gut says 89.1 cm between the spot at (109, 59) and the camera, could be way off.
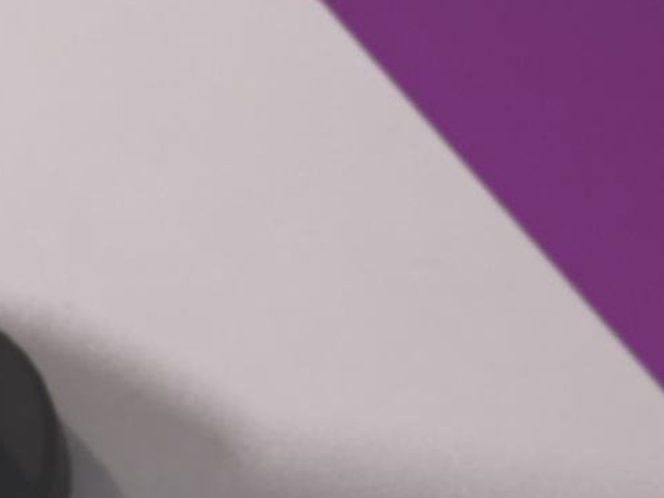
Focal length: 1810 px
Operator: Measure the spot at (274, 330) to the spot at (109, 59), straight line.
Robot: 14 cm
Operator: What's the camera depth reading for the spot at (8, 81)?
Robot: 71 cm
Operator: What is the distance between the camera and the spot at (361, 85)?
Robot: 70.3 cm
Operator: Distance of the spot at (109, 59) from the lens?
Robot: 71.4 cm
